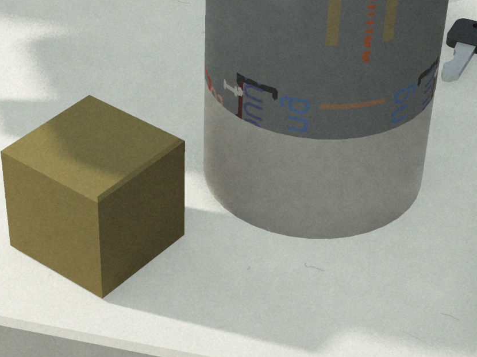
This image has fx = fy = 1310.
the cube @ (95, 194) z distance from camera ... 38 centimetres
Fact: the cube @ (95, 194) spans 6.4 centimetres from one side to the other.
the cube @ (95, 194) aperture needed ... 6.4 centimetres
